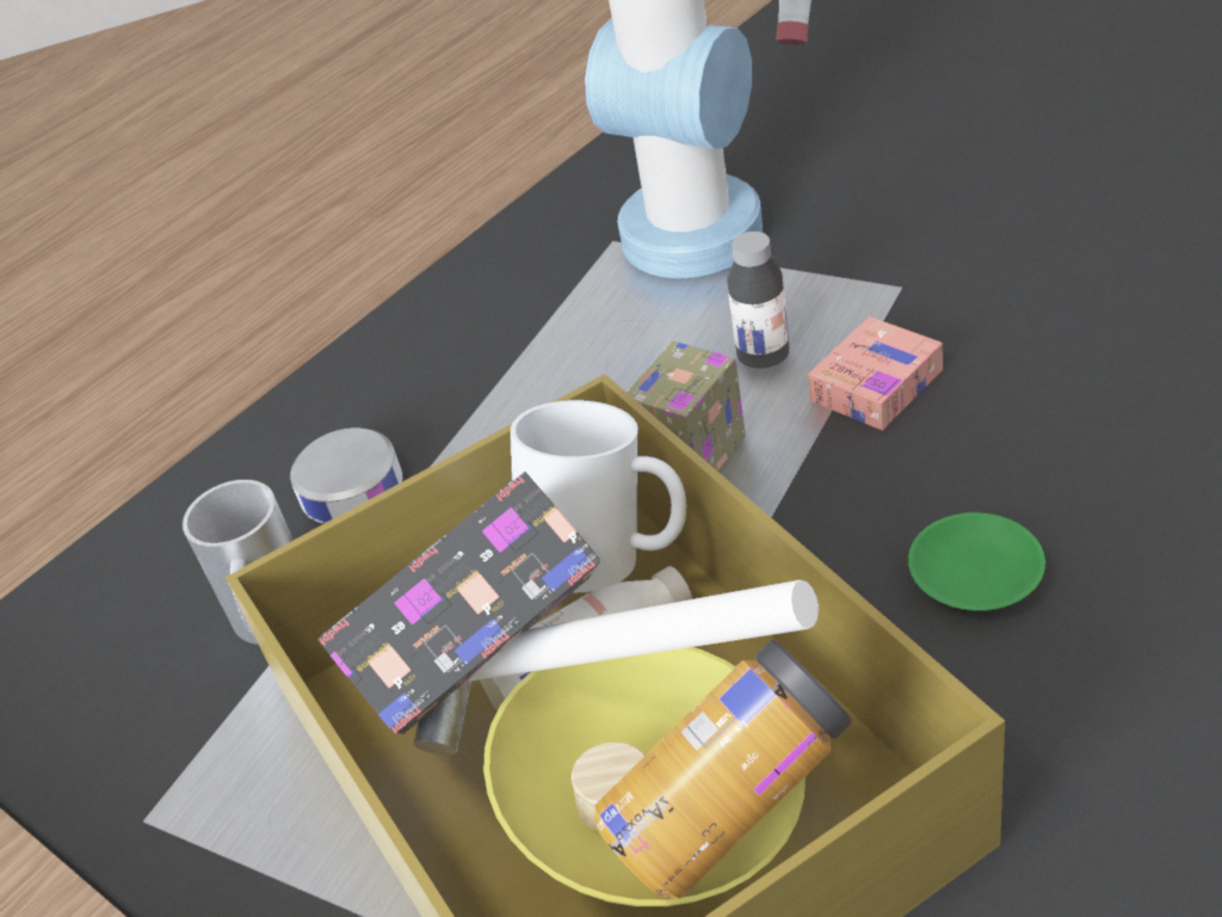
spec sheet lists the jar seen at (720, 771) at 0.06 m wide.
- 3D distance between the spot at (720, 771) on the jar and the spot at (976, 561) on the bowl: 0.34 m.
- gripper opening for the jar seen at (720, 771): 0.06 m.
